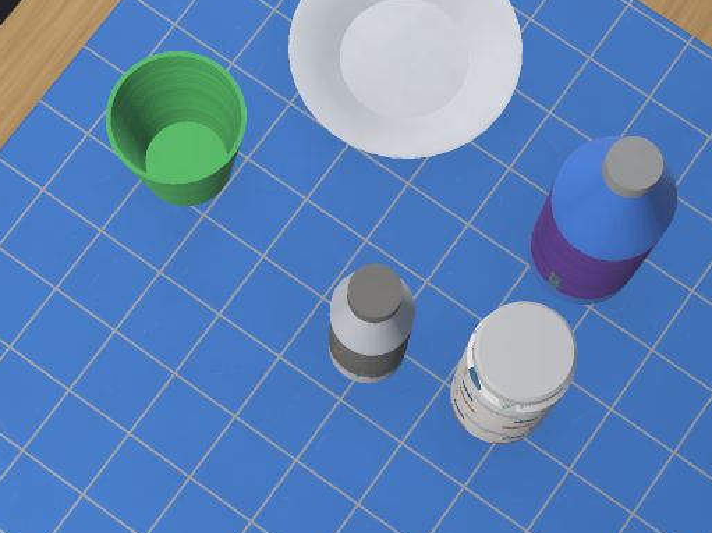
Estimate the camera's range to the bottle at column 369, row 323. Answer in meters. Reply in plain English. The depth of the bottle at column 369, row 323 is 0.875m.
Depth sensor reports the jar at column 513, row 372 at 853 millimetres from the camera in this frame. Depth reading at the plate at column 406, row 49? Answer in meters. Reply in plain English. Along the camera's viewing axis, the plate at column 406, row 49 is 1.04m out.
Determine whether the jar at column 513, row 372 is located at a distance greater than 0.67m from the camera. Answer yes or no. Yes.
